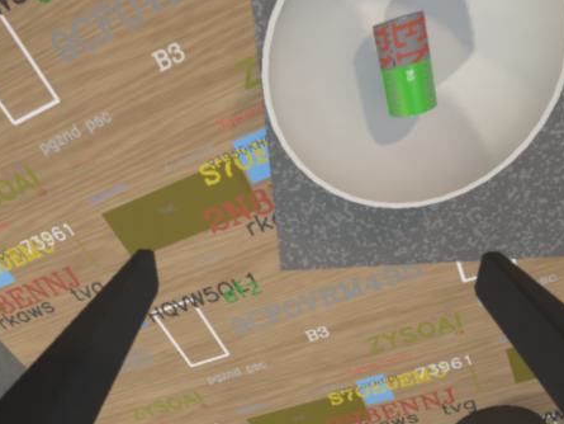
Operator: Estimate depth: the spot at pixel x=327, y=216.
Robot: Roughly 0.26 metres.
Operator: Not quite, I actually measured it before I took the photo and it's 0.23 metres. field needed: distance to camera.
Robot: 0.23 metres.
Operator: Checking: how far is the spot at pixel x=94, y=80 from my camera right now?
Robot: Roughly 0.196 metres.
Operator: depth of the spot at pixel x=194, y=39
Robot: Roughly 0.184 metres.
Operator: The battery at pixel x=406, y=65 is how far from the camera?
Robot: Roughly 0.162 metres.
